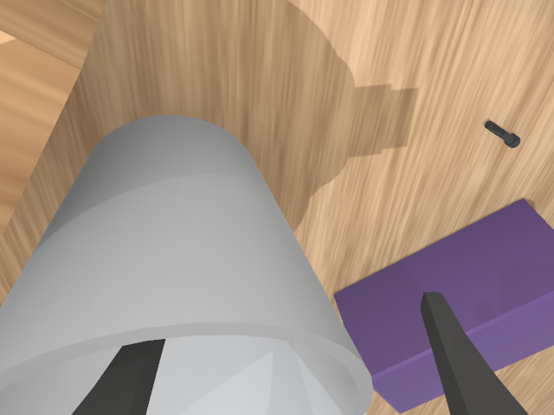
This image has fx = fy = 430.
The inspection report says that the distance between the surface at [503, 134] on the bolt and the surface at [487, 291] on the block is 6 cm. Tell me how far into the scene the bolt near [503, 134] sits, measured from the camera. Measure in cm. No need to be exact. 15 cm.
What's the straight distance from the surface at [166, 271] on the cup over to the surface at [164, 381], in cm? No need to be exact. It comes to 7 cm.
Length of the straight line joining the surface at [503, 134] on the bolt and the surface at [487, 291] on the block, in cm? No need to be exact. The stated value is 6 cm.
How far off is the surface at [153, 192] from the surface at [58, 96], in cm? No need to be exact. 3 cm
